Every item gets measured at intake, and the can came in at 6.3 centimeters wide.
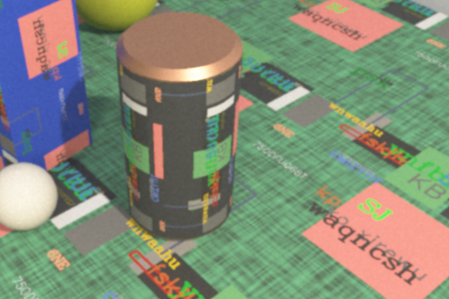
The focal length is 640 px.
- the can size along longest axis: 13.2 centimeters
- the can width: 6.3 centimeters
